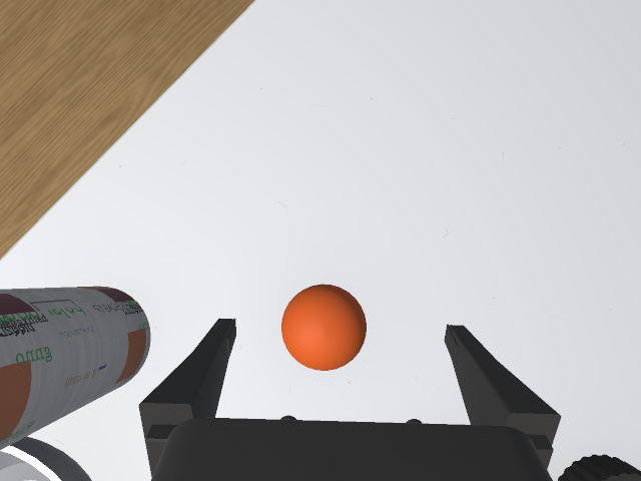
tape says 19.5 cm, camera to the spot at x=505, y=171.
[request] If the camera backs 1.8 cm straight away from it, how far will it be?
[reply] 21.3 cm.
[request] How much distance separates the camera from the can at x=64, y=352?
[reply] 12.5 cm.
